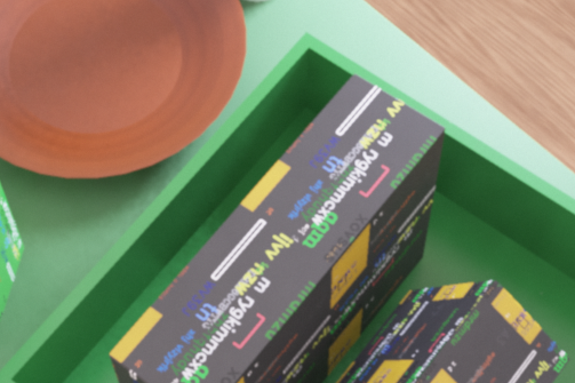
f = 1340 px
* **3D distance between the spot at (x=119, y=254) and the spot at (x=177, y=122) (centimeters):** 14.4
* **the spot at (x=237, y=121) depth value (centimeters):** 83.1
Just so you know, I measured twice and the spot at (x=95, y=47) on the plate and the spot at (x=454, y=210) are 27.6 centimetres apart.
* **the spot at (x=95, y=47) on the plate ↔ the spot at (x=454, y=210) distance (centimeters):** 27.6
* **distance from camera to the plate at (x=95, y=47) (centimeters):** 94.2
